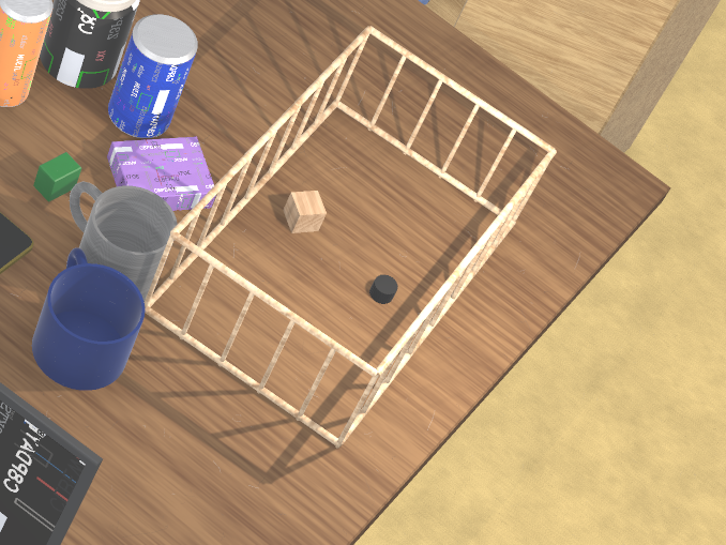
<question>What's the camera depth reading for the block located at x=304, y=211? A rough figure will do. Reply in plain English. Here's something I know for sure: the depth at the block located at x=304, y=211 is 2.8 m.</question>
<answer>Measured from the camera, the block located at x=304, y=211 is 2.8 m away.</answer>
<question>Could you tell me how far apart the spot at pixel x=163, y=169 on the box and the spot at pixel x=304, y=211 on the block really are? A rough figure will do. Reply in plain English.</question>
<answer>A string stretched from the spot at pixel x=163, y=169 on the box to the spot at pixel x=304, y=211 on the block would measure 0.2 m.</answer>
